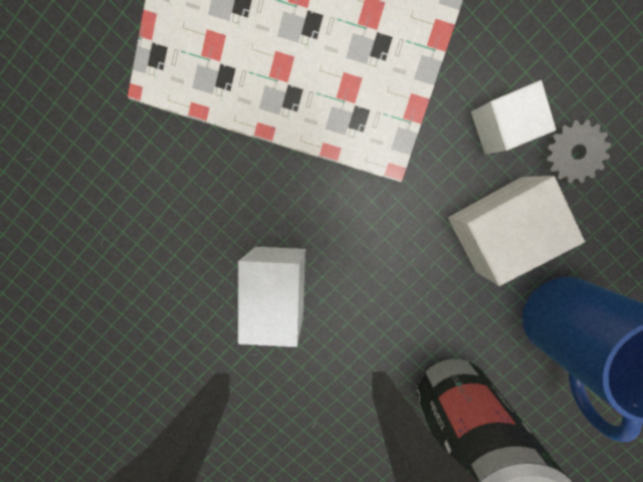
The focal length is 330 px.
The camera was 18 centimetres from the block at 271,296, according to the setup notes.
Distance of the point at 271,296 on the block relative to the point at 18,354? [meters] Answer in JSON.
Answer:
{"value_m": 0.201}
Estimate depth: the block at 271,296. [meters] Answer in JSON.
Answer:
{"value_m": 0.18}
